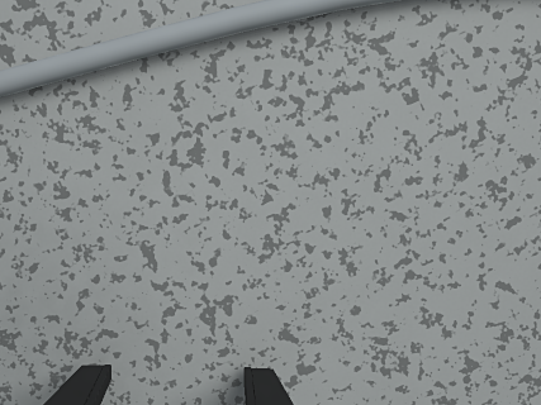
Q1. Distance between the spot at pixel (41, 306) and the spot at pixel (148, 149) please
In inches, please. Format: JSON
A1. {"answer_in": 1.9}

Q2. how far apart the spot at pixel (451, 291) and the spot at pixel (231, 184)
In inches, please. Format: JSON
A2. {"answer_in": 2.4}

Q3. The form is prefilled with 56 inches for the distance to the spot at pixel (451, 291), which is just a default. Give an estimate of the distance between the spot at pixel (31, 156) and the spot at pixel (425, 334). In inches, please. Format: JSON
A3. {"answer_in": 4.1}

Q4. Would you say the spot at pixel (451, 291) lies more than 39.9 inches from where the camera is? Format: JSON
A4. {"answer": false}

